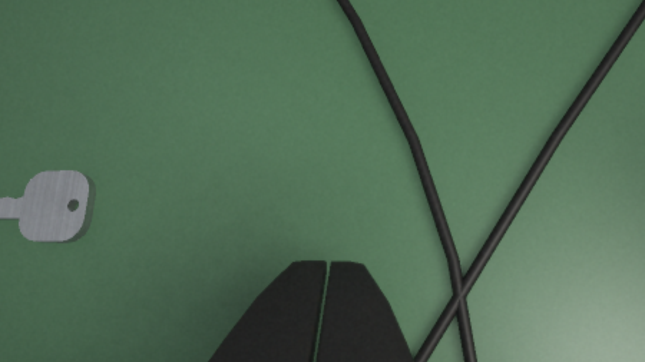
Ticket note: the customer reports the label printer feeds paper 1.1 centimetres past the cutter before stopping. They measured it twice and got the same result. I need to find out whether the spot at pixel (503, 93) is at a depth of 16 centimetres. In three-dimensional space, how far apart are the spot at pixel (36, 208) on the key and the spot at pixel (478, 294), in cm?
14
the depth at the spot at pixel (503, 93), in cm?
14
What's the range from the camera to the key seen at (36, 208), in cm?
16
